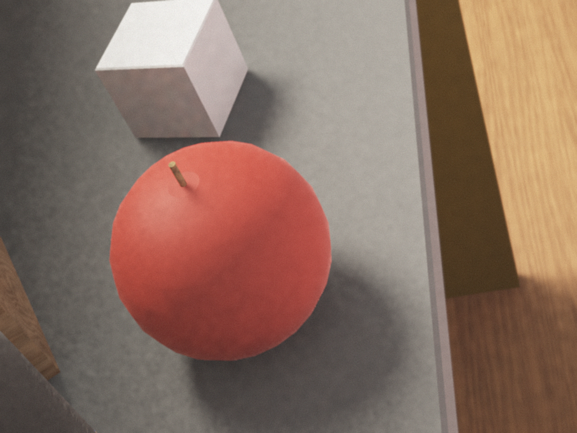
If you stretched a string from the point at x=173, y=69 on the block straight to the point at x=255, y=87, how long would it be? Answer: 2.2 inches
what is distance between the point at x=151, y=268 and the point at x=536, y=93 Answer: 44.4 inches
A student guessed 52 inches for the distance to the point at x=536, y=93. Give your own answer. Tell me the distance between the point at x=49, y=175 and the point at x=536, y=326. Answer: 30.9 inches
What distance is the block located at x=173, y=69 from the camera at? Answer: 16.5 inches
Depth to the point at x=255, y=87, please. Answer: 18.3 inches
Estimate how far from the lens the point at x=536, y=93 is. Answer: 53.5 inches
